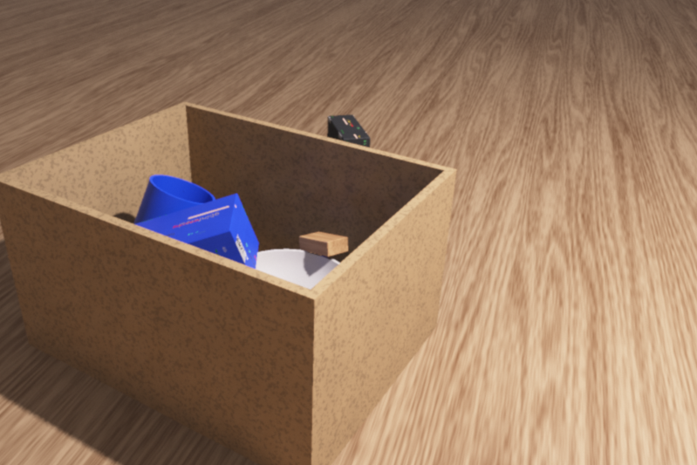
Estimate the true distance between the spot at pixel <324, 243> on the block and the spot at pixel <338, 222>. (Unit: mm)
101 mm
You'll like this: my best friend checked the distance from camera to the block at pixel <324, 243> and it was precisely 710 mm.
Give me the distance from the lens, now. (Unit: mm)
710 mm
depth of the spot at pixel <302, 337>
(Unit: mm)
514 mm
